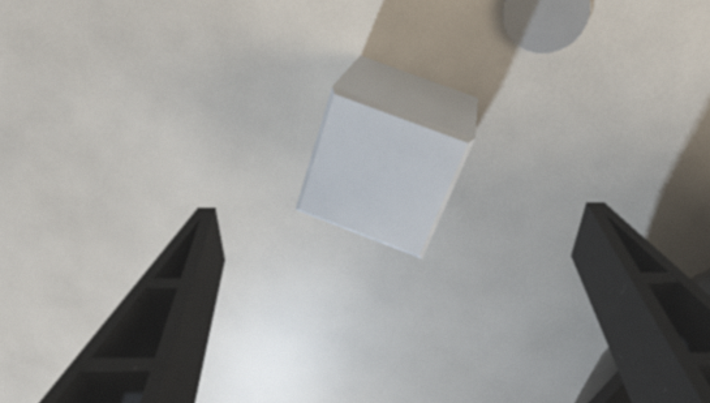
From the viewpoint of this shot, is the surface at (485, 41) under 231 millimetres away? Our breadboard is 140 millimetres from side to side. yep
